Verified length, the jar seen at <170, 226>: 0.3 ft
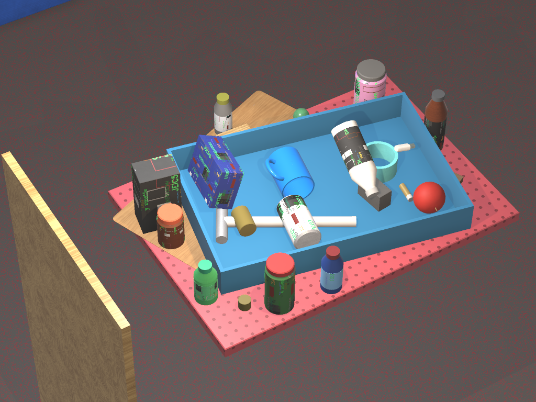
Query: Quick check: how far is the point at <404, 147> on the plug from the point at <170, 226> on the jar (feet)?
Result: 1.7 ft
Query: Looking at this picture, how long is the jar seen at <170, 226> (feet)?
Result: 0.3 ft
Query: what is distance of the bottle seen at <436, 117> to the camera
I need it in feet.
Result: 10.8 ft
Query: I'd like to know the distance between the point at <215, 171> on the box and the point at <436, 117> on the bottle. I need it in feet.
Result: 1.6 ft
